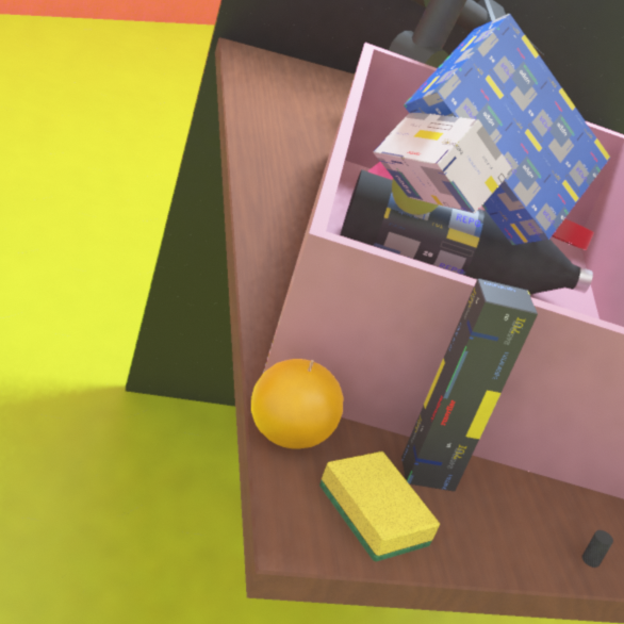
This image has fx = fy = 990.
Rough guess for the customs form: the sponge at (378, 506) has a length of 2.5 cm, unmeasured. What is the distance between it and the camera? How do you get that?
True size ≈ 9.3 cm
Endpoints: (347, 459), (413, 551)
Size in pixels = sqrt((413 - 347)^2 + (551 - 459)^2) = 113 px
Distance from the camera = focal length * true size / size in pixels = 990 * 9.3 / 113 = 81.5 cm
